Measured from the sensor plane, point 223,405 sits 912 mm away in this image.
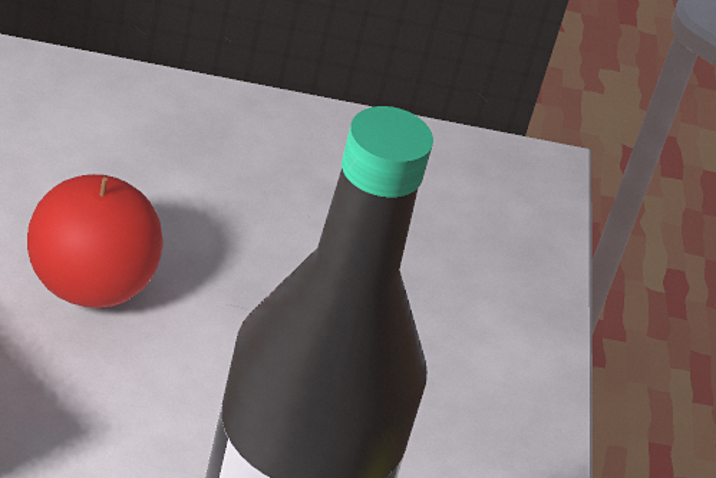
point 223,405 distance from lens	912 mm
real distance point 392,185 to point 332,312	63 mm
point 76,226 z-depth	1116 mm
